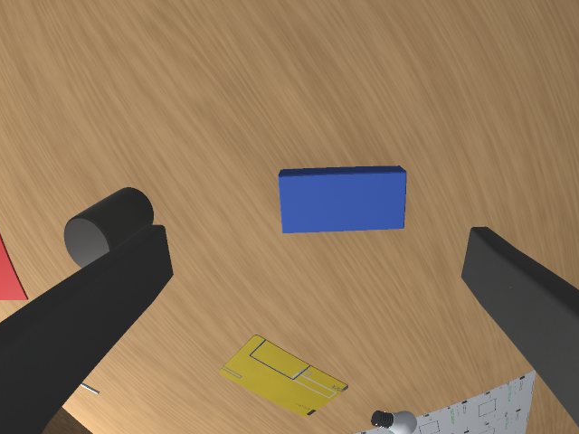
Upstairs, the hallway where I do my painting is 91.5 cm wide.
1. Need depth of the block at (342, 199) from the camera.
16.4 cm
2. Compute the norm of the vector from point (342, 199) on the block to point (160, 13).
14.1 cm
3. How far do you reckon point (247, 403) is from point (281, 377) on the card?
4.8 cm
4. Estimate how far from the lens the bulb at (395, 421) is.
22.4 cm
